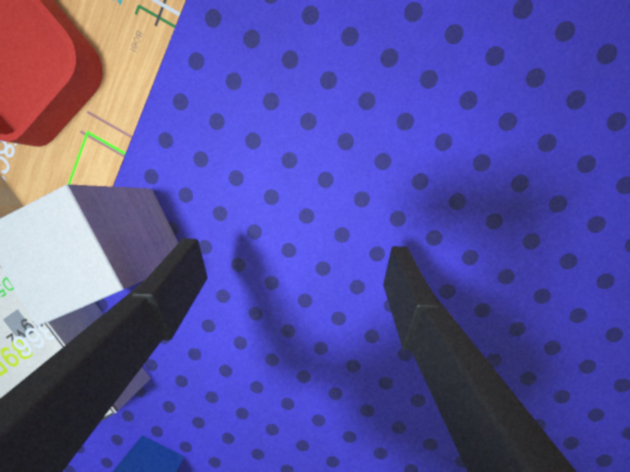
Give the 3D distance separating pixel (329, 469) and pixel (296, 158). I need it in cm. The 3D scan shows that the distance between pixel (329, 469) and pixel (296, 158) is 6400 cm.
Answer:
Roughly 21 cm. The 6400 cm figure must have the wrong number or unit.
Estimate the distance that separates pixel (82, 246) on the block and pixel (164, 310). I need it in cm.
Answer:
5.3 cm
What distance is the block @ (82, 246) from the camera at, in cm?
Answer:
10.7 cm
